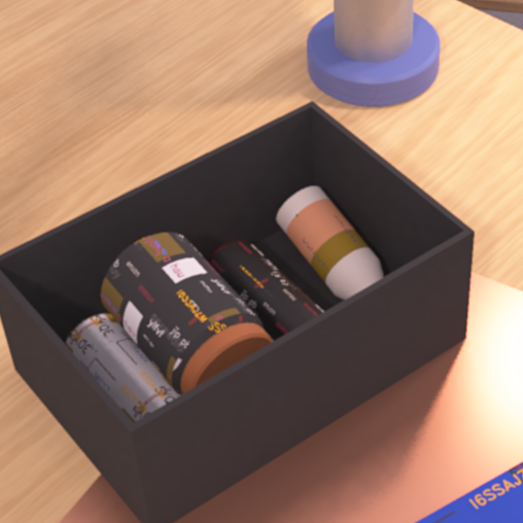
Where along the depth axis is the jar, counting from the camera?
96.2 cm.
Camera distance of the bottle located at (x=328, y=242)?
109.9 cm.
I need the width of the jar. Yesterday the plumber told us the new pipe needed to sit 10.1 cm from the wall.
7.7 cm.
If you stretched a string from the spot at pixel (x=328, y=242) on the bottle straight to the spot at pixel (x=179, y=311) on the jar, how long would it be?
17.7 cm.
